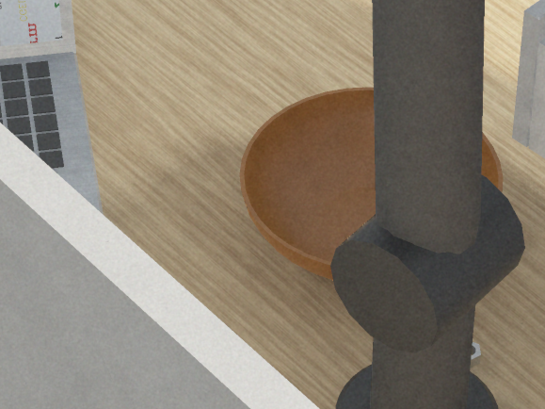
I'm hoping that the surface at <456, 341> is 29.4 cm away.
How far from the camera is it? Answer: 157.8 cm
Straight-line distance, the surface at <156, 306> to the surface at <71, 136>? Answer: 83.8 cm
